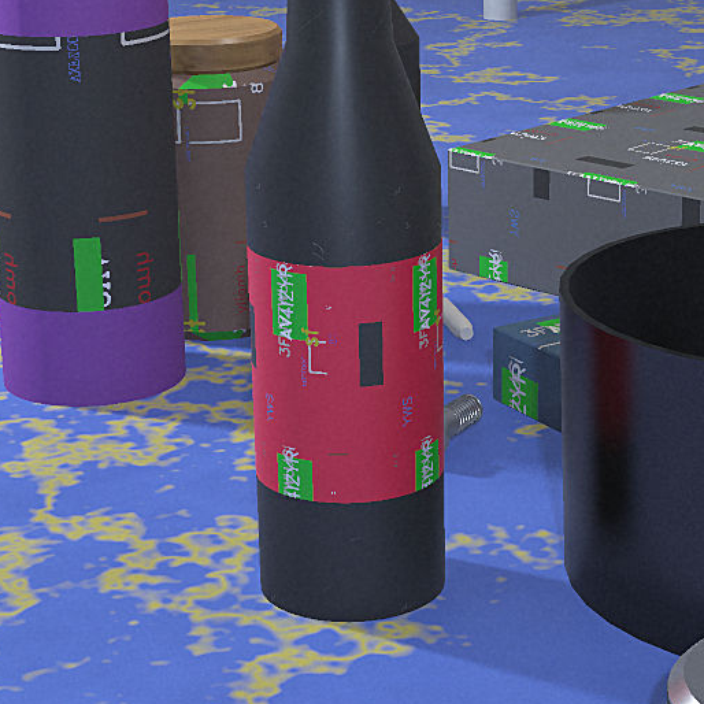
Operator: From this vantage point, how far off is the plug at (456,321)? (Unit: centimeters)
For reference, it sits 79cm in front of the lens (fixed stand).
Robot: That's 79cm.
